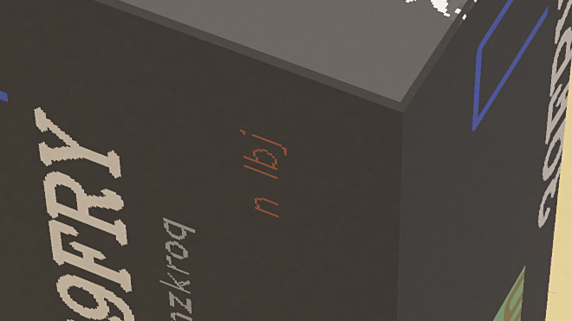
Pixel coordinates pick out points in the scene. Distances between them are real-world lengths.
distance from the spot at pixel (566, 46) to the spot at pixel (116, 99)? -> Roughly 7.8 cm.
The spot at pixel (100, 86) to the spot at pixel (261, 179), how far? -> Roughly 2.5 cm.
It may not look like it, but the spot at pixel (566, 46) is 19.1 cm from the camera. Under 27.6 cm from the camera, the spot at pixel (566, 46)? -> Yes.
